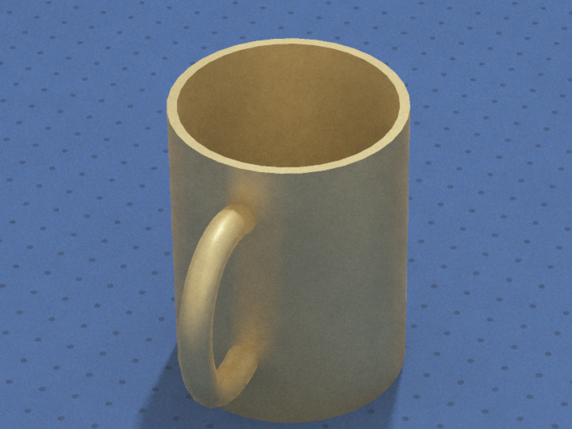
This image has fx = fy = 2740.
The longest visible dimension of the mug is 4.6 inches.
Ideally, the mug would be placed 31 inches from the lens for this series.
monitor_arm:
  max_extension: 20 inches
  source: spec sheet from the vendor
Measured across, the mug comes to 2.8 inches.
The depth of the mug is 31.4 inches.
